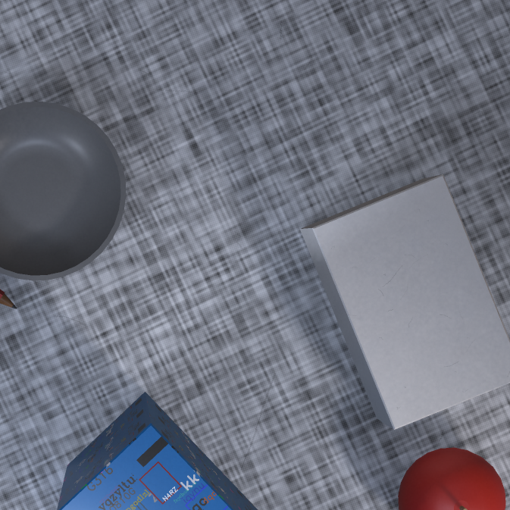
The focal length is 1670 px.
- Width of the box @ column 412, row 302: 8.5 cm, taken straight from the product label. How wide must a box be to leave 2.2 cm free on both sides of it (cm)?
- 12.9 cm
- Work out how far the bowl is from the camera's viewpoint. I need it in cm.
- 98.5 cm
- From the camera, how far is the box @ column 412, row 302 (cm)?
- 92.3 cm
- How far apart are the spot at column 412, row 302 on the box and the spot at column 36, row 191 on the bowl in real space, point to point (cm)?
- 22.8 cm
